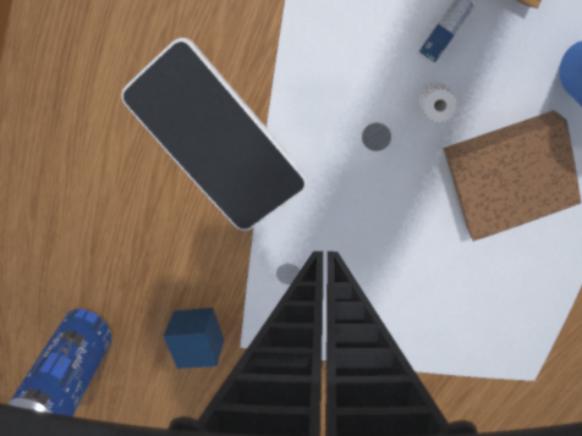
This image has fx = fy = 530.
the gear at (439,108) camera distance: 36 centimeters
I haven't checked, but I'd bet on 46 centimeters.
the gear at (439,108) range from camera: 36 centimeters
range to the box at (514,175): 36 centimeters
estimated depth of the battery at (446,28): 33 centimeters
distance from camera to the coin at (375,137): 38 centimeters
